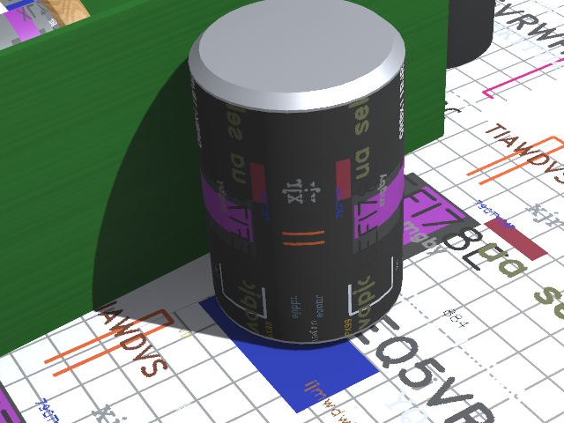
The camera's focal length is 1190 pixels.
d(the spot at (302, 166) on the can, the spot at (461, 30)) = 22.4cm
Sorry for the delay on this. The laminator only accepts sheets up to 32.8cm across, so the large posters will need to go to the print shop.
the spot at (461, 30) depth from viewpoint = 58.5cm
